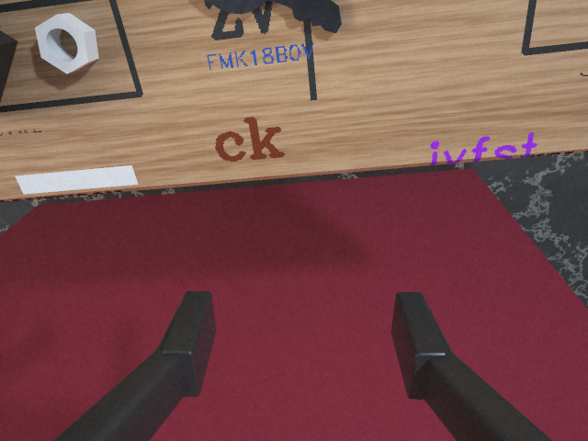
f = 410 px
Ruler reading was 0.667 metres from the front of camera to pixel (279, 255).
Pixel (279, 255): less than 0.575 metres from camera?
No
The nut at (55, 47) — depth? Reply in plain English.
0.114 metres.
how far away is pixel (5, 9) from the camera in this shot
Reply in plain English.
That's 0.113 metres.
